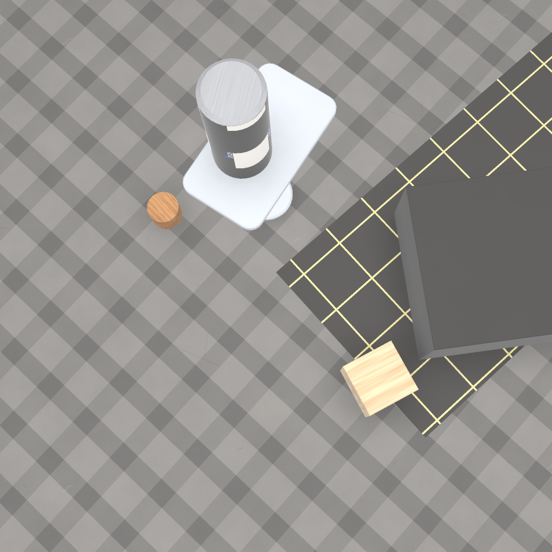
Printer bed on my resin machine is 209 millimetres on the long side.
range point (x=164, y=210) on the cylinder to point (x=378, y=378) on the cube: 282 millimetres
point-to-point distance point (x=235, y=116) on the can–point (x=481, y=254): 299 millimetres
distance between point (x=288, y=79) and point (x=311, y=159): 163 millimetres
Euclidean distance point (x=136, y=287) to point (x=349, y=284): 226 millimetres
